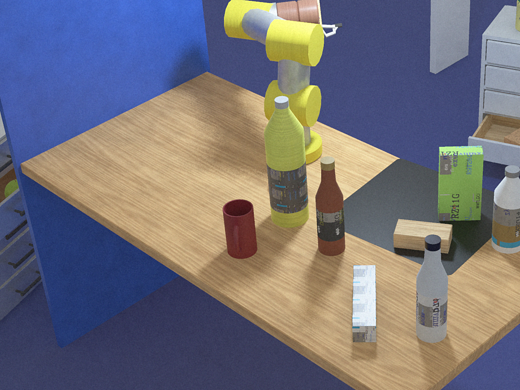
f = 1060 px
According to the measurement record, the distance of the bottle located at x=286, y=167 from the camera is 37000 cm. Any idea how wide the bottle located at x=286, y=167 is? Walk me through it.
37000 cm can't be right, so I'll go by the picture.
Depth ≈ 235.4 cm
Edge pixels: (266, 163), (305, 160)
Size in the image = √((305 - 266)² + (163 - 160)²) = 39 px
Real size = depth · size in the image / focal length = 235.4 · 39 / 1060 = 8.7 cm
